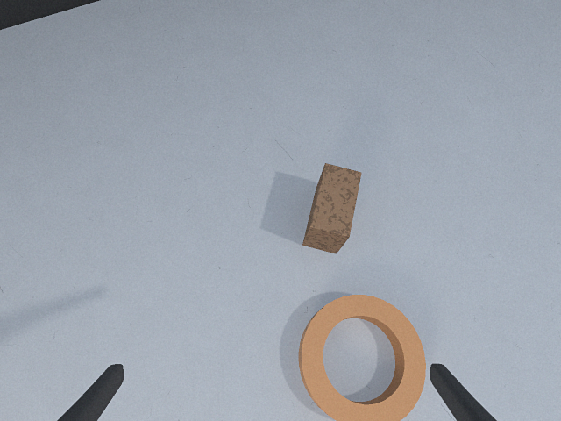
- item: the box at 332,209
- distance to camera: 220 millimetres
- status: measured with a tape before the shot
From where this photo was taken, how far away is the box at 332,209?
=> The depth is 220 millimetres.
